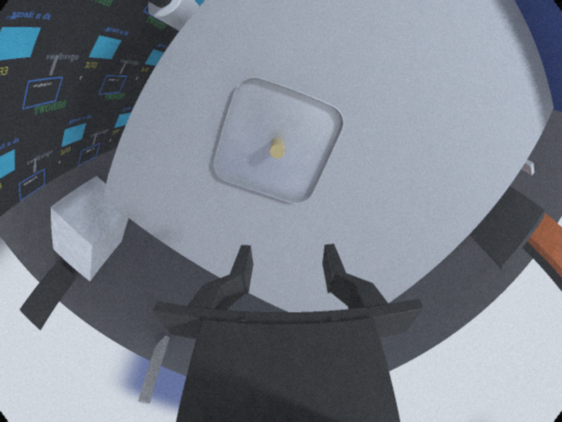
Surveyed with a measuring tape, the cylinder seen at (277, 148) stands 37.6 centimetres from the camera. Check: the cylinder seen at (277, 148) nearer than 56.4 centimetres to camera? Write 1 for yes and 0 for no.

1

